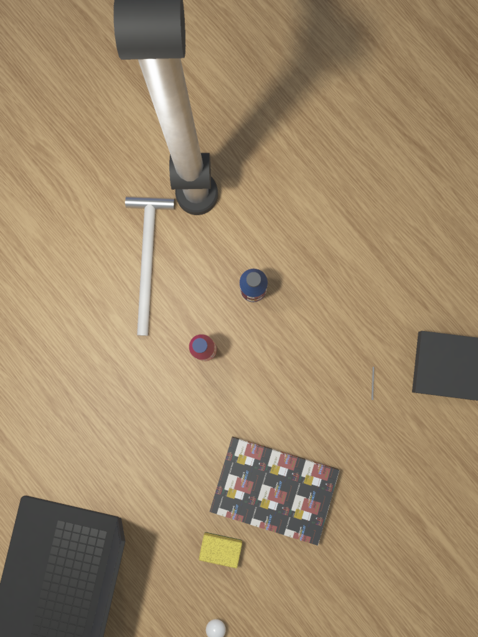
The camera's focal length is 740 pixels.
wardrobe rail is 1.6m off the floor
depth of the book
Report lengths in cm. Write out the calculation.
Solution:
Actual size ≈ 16.8 cm
Edge pixels: (263, 528), (286, 453)
Size in pixels = √((286 − 263)² + (528 − 453)²) = 78 px
Distance from the camera = focal length × actual size / size in pixels = 740 × 16.8 / 78 = 159.4 cm
